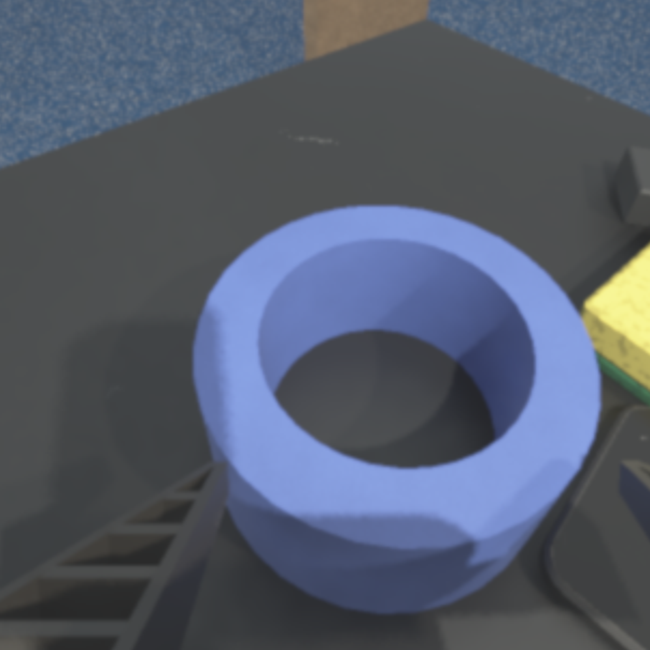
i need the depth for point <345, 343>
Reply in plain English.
Around 21.3 centimetres.
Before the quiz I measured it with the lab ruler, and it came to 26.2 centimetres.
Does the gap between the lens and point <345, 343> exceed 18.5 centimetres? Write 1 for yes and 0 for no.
1
